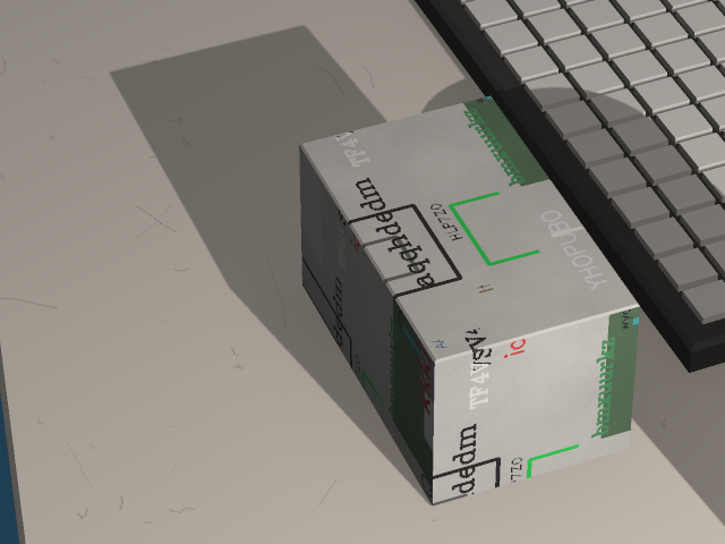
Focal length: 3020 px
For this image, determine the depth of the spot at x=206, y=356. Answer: 1084 mm.
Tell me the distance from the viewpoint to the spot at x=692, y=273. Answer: Close to 1091 mm.
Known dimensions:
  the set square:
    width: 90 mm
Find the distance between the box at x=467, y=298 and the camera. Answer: Depth: 1005 mm.
